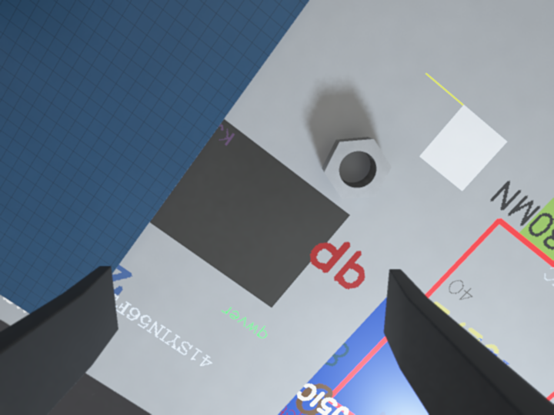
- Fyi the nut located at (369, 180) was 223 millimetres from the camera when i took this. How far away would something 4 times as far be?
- It works out to 892 millimetres.
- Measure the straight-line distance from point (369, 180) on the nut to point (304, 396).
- I get 161 millimetres.
